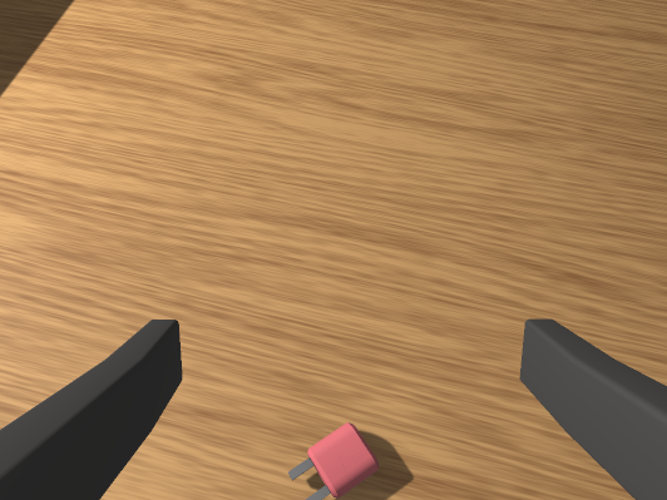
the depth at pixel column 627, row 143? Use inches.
Around 21.6 in.
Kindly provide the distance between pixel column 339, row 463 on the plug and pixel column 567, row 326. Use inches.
9.1 in
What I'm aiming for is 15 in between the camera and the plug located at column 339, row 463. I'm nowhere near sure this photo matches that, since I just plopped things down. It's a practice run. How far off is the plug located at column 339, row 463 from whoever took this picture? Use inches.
Around 13.9 in.
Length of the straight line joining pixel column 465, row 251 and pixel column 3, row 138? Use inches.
About 19.1 in apart.
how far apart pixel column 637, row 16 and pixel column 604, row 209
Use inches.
I'd say 12.7 in.
